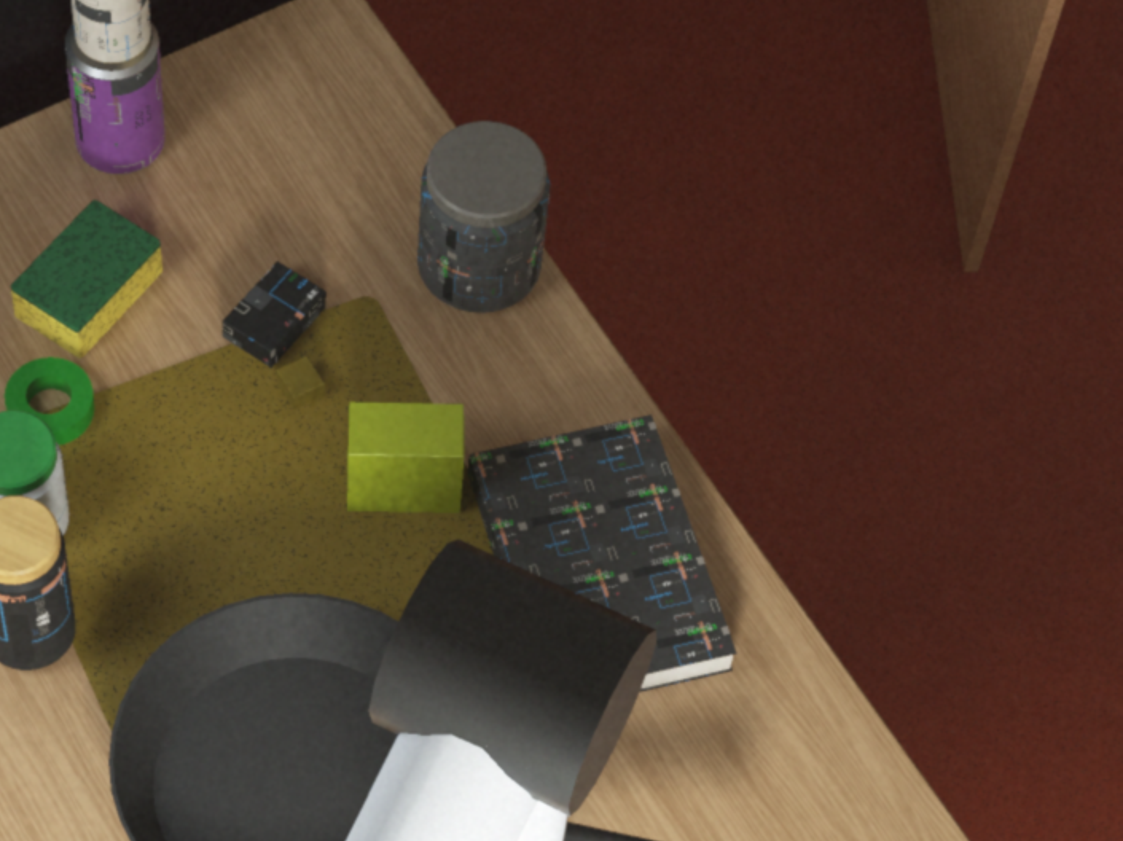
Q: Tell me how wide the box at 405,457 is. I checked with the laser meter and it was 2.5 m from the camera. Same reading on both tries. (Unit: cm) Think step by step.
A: Distance from the camera ~ 250.0 cm (from the question)
Edge pixels: (349, 456), (462, 458)
Apparent span = sqrt((462 - 349)**2 + (458 - 456)**2) = 113 px
Focal length ~ 3210 px
Real span = distance from the camera * apparent span / focal length = 250.0 * 113 / 3210 = 8.8 cm
